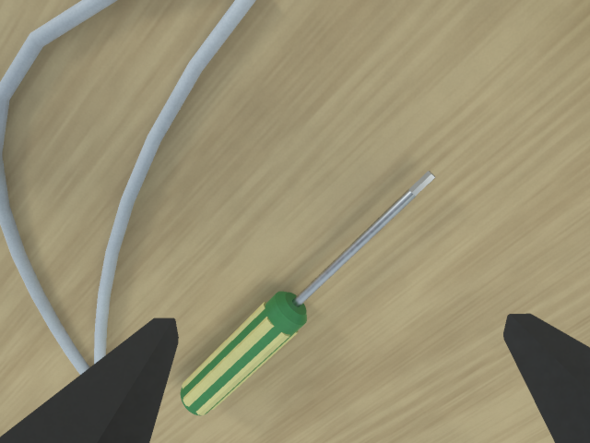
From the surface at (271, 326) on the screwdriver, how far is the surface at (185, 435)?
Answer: 0.107 m
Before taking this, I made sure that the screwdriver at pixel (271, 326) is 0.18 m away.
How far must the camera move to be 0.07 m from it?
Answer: 0.11 m
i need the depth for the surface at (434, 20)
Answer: 0.145 m
